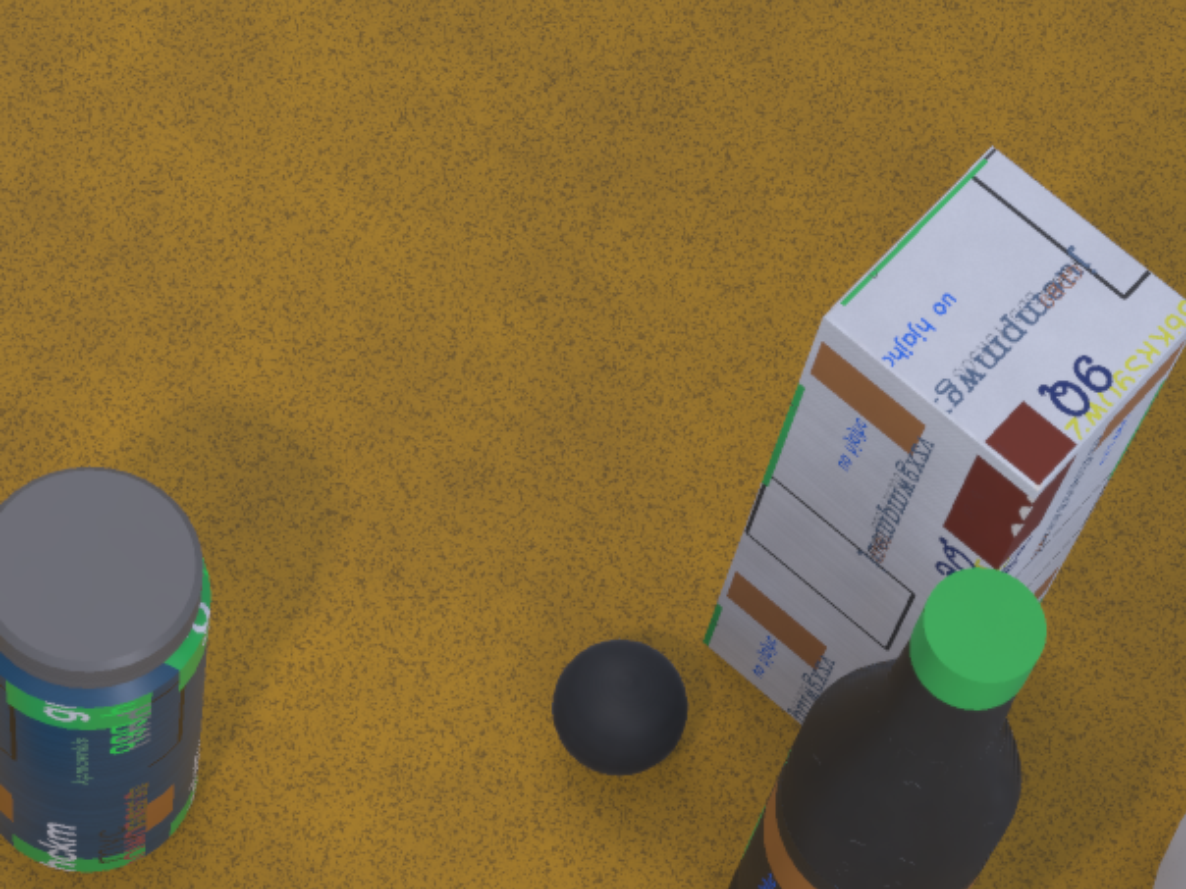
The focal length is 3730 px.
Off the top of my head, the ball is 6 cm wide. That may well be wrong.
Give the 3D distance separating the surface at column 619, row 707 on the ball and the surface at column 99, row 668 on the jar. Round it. Around 19 cm, point to point.
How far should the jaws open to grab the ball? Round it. My estimate is 4 cm.
